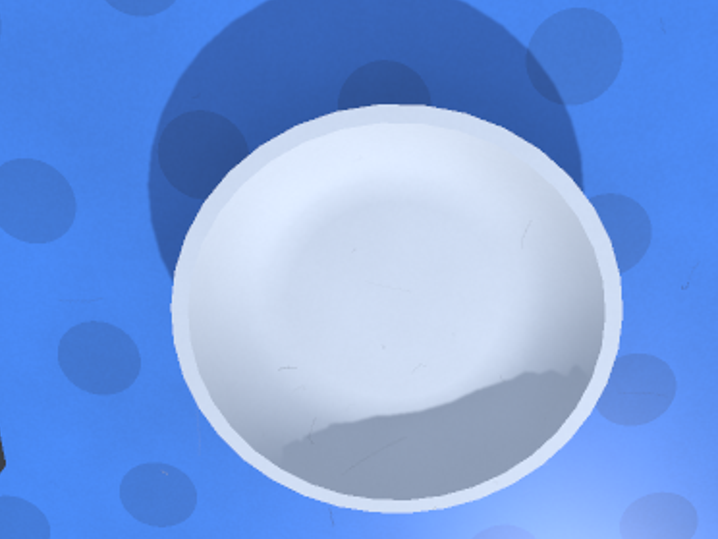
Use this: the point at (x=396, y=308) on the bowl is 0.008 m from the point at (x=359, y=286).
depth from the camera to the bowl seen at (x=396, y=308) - 0.148 m
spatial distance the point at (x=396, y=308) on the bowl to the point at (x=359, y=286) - 0.008 m
